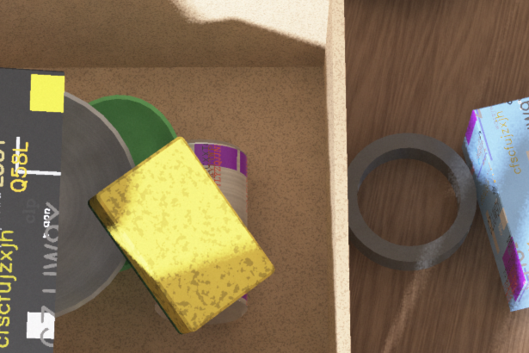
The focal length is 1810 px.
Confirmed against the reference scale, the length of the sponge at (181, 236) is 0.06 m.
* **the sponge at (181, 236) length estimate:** 0.06 m
